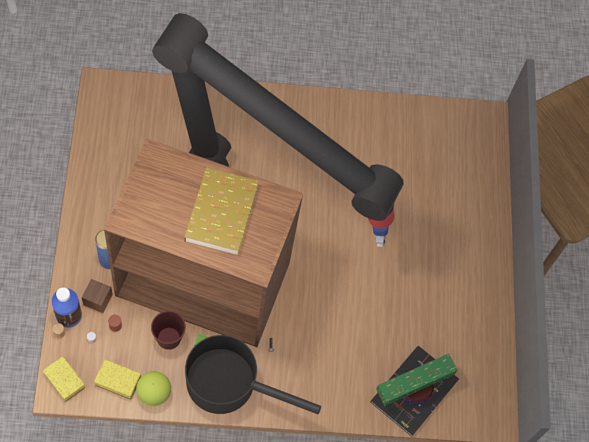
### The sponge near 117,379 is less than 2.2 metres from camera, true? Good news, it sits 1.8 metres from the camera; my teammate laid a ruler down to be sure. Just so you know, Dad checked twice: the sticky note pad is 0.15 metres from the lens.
Yep

